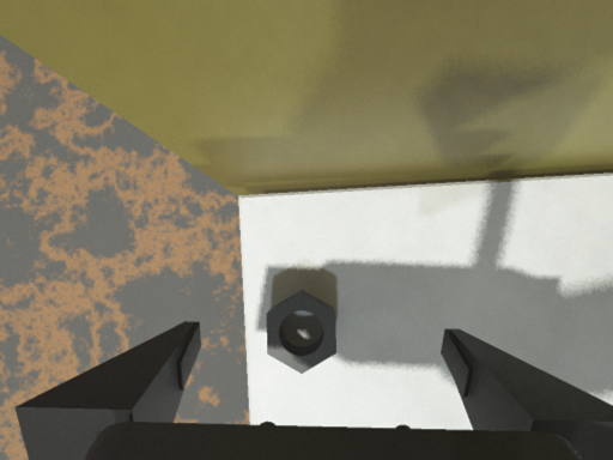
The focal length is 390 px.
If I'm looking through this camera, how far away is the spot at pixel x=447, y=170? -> 241 mm
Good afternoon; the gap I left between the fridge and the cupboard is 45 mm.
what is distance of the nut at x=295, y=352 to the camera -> 223 mm
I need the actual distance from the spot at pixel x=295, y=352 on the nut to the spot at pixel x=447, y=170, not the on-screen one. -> 141 mm
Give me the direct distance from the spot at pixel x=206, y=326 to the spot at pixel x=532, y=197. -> 735 mm
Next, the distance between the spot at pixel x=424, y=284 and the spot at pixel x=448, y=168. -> 71 mm
